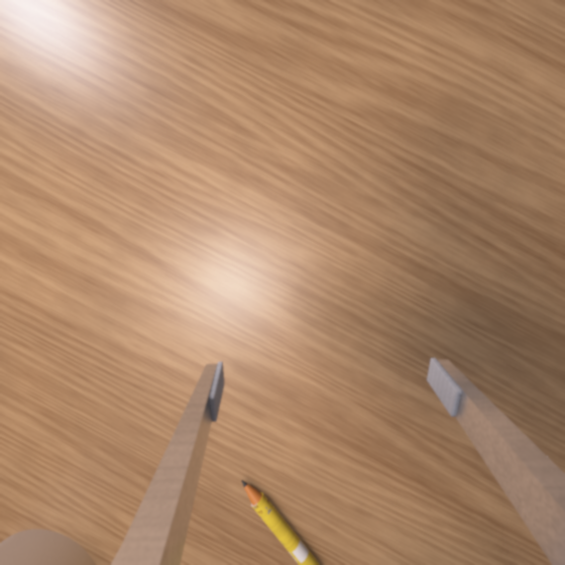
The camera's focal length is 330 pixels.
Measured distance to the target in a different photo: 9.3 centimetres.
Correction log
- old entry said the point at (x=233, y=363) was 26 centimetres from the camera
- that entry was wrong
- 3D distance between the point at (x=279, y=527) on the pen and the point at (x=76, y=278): 20.8 centimetres
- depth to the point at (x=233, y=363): 21.6 centimetres
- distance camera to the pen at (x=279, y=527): 21.5 centimetres
